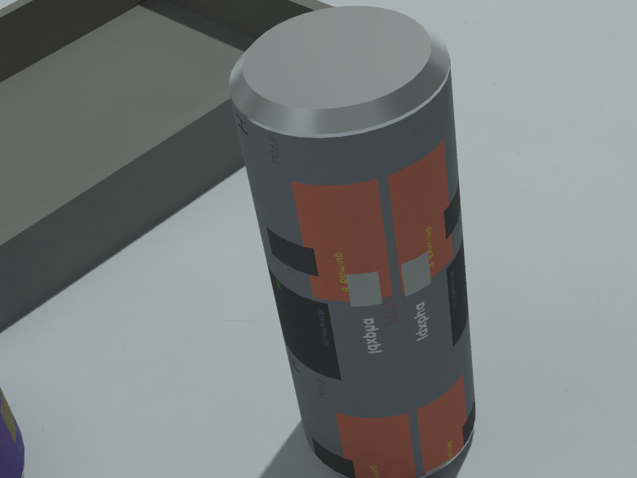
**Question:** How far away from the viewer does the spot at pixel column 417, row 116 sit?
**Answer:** 261 millimetres

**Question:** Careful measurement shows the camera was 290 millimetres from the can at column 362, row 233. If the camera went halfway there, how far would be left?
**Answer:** 145 millimetres

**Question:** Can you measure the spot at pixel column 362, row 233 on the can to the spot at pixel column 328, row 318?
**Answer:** 33 millimetres

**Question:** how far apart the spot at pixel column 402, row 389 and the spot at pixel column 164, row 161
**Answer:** 178 millimetres

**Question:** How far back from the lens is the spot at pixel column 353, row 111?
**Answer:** 270 millimetres

